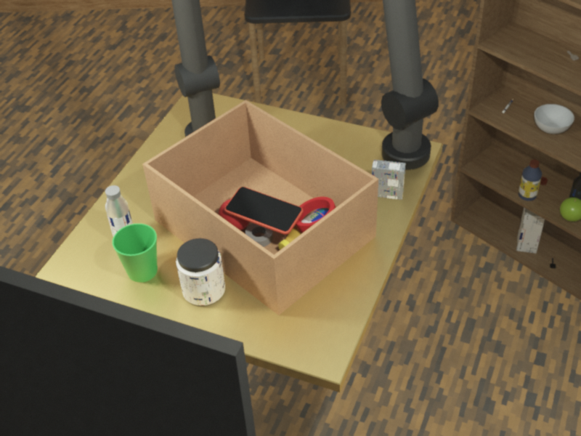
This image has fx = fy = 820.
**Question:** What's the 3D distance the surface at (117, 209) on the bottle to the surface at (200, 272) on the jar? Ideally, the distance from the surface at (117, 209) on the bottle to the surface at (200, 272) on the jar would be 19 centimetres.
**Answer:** 25.8 centimetres

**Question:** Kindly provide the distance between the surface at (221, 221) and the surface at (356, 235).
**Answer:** 30.2 centimetres

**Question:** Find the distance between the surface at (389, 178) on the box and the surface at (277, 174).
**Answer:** 27.8 centimetres

